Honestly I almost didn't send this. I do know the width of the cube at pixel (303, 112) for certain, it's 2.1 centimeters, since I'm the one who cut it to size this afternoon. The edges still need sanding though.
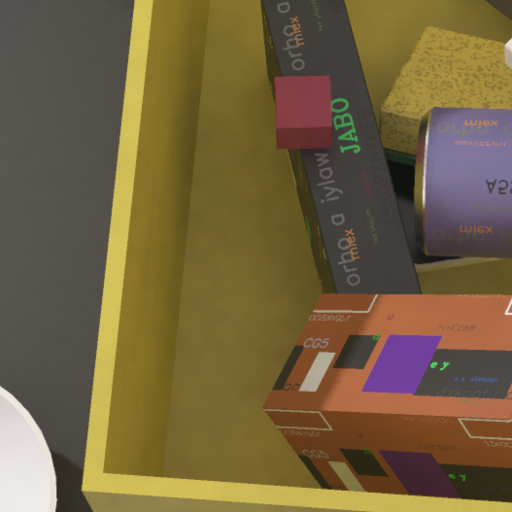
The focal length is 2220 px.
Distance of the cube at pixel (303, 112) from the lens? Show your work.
Physical size ≈ 2.1 cm (your figure)
Opposite edges: (275, 113), (330, 111)
Size in pixels = √((330 - 275)² + (113 - 111)²) = 55 px
Distance from the camera = focal length × physical size / size in pixels = 2220 × 2.1 / 55 = 84.8 cm
